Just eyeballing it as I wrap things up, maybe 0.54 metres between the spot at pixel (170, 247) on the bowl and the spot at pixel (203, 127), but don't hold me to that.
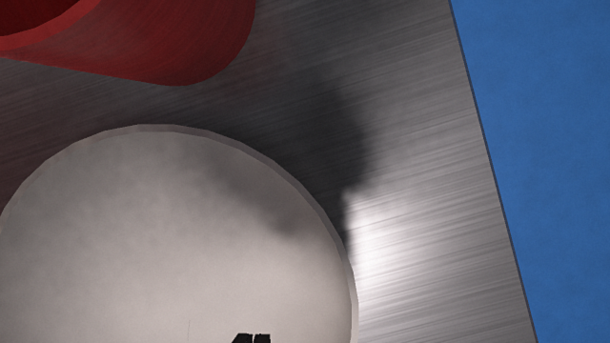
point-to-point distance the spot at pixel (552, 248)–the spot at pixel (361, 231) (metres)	1.03
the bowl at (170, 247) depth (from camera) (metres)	0.21
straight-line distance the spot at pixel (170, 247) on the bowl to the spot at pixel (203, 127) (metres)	0.06
